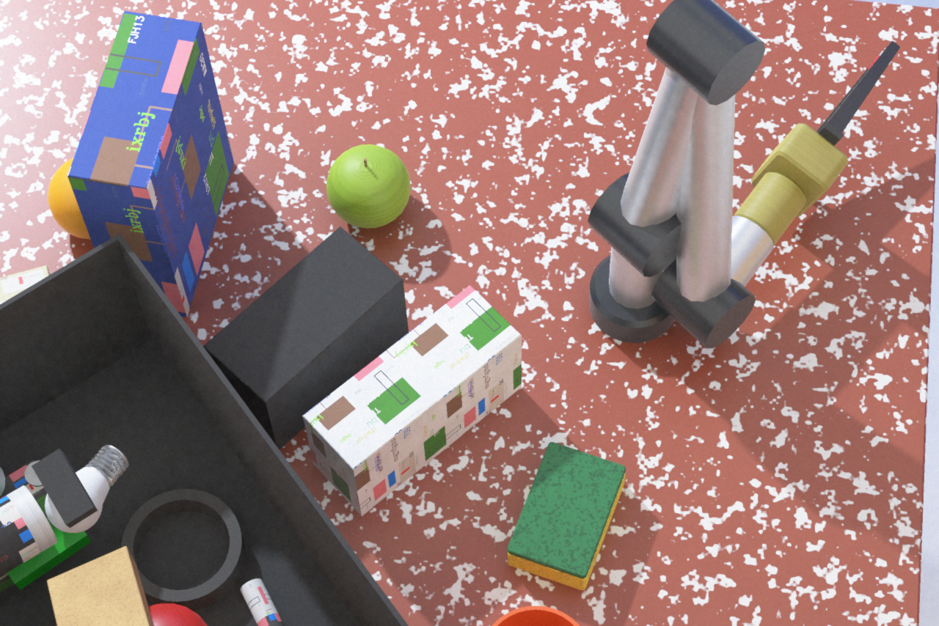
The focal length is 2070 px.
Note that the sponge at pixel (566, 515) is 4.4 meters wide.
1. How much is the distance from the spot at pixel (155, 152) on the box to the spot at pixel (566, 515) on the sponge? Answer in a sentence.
My estimate is 0.43 meters.
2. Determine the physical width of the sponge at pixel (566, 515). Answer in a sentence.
4.4 meters can't be right. It looks like about 0.07 meters.
